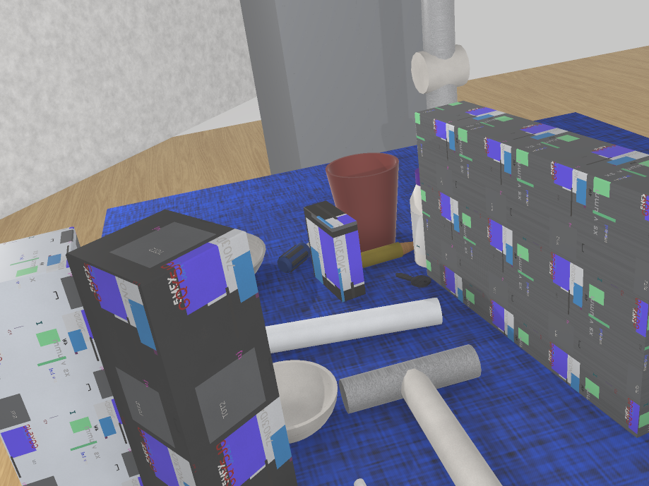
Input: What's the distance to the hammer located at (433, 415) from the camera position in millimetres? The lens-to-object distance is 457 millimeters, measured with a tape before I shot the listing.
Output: 457 millimeters.
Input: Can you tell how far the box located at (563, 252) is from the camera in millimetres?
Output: 462 millimeters.
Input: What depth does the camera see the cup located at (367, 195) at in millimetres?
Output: 710 millimeters.
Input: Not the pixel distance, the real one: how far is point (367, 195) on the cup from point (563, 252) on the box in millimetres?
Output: 284 millimeters.
